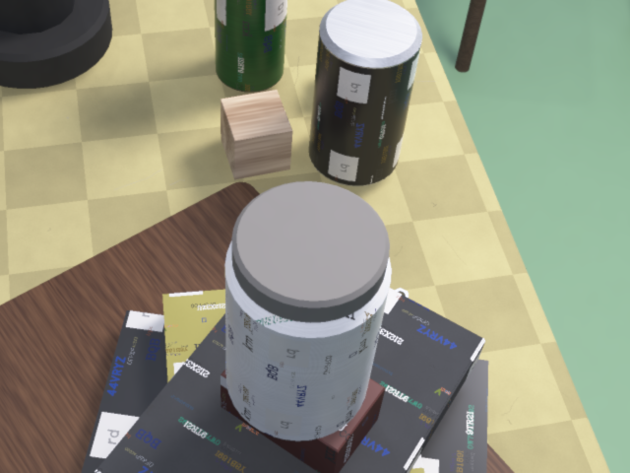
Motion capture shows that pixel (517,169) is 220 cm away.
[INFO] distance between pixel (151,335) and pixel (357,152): 24 cm
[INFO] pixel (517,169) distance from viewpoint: 220 cm
